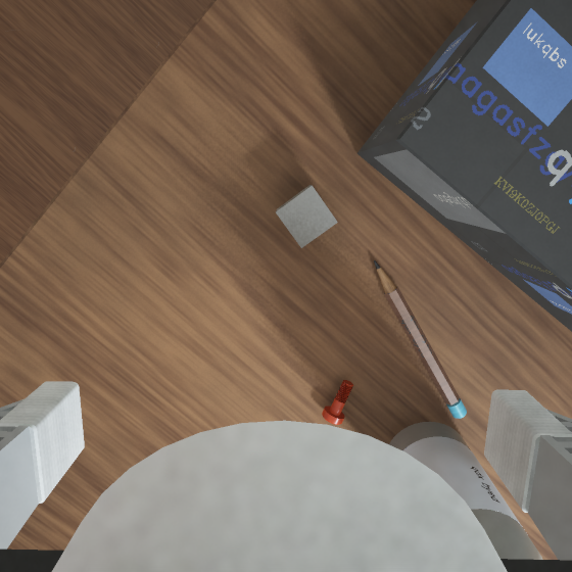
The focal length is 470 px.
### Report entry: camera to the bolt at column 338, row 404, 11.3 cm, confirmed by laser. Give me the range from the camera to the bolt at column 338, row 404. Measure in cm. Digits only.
11.3

